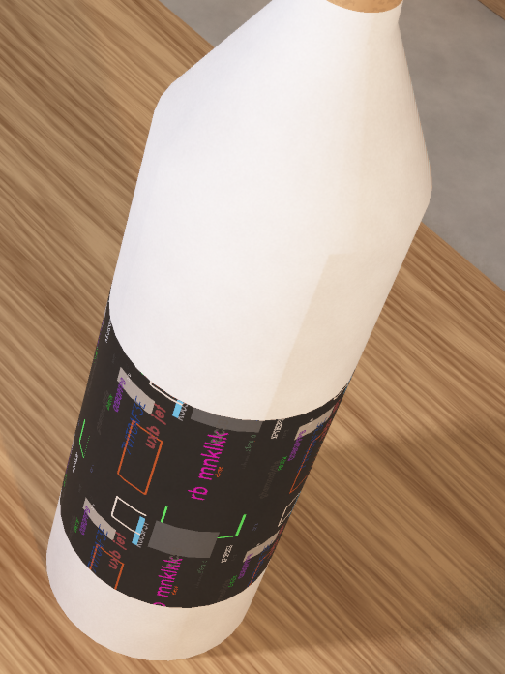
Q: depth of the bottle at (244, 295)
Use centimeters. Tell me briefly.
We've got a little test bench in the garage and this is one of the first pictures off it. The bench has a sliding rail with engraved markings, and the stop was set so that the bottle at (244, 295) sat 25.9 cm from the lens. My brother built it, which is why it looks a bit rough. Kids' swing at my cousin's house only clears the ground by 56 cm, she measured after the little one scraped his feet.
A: The distance from the camera to the bottle at (244, 295) is 25.9 cm.
